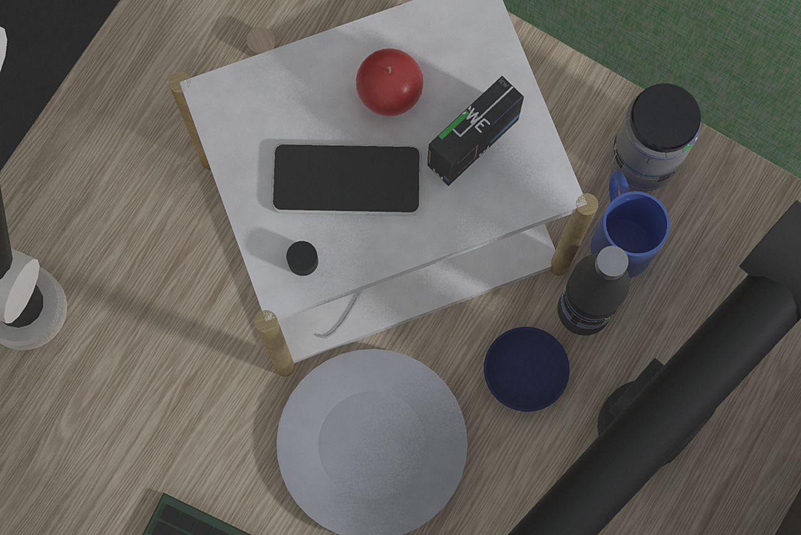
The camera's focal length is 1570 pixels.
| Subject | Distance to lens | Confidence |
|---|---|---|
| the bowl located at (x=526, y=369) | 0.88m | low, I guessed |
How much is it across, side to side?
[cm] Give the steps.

Depth ≈ 170.4 cm
Endpoints: (484, 369), (569, 369)
Span in the image = 569 - 484 = 85 px
True span = depth × span in the image / focal length = 170.4 × 85 / 1570 = 9.2 cm
